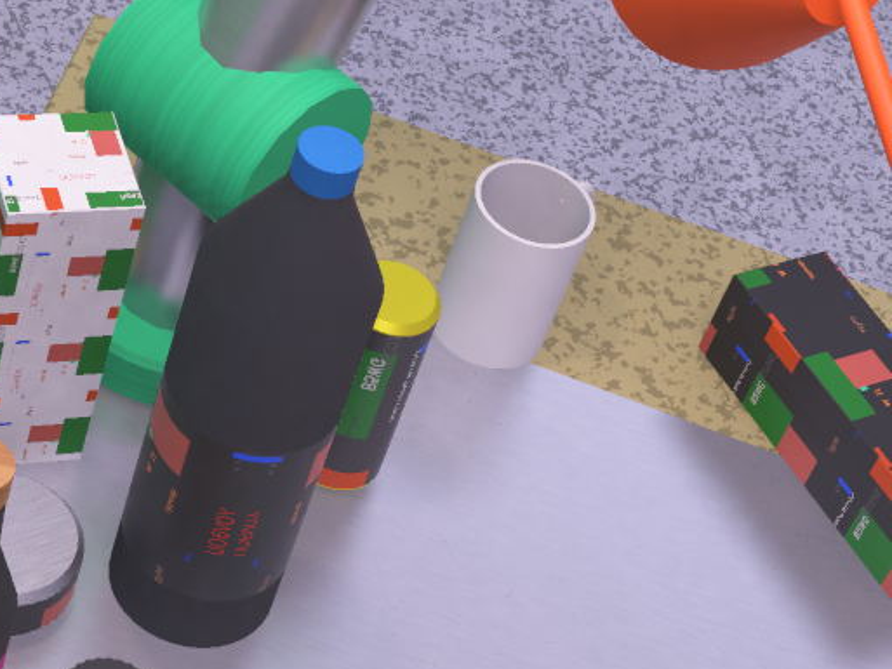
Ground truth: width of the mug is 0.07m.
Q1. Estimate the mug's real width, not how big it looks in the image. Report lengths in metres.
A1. The width of the mug is 0.07m.

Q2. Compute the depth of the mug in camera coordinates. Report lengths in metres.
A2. The z-distance from the camera to the mug is 1.5m.

